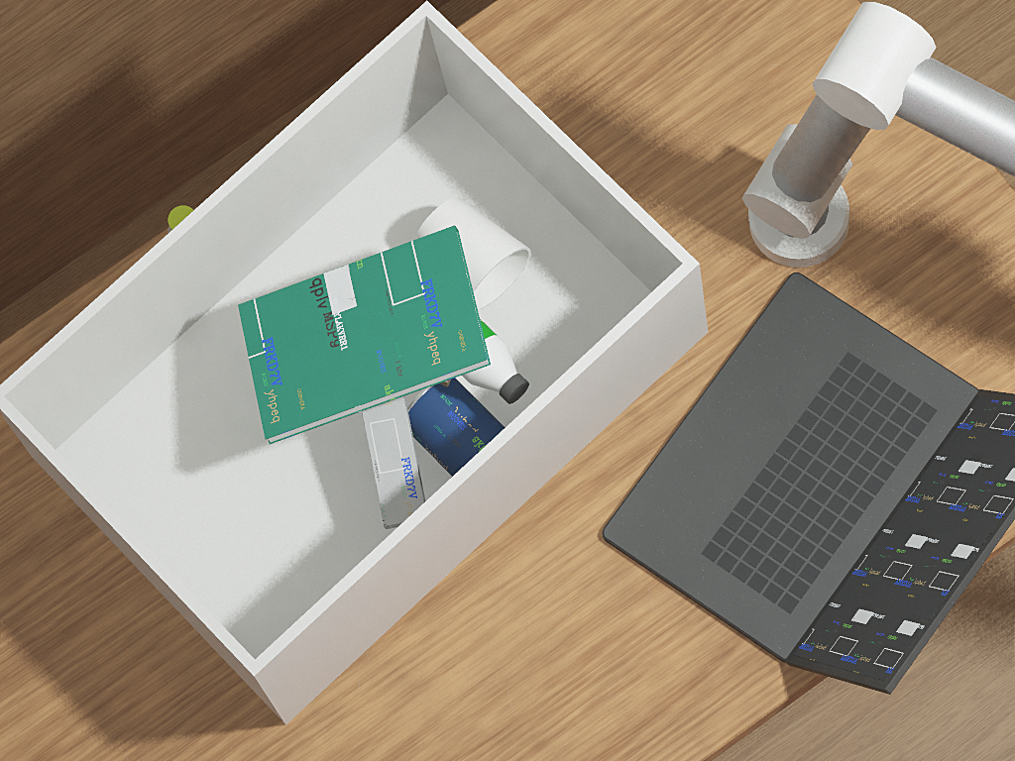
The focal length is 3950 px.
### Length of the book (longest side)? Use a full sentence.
The longest visible dimension of the book is 0.24m.

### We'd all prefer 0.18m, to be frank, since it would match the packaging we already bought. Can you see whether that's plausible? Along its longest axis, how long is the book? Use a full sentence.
The overall length of the book works out to 0.24m.

